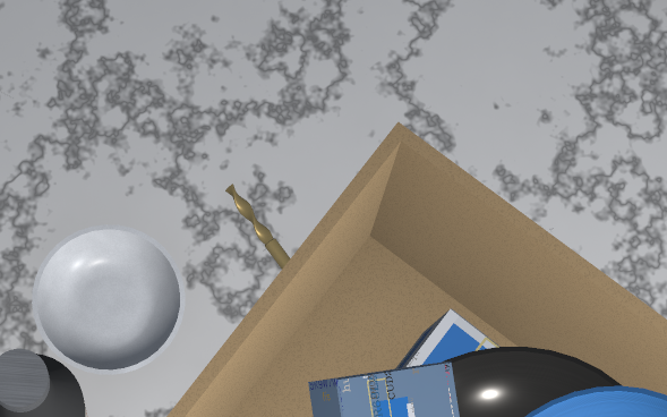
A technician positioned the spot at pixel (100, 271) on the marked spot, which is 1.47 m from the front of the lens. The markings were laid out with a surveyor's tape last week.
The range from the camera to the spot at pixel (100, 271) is 1.47 m.
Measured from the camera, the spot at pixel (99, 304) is 1.47 m away.
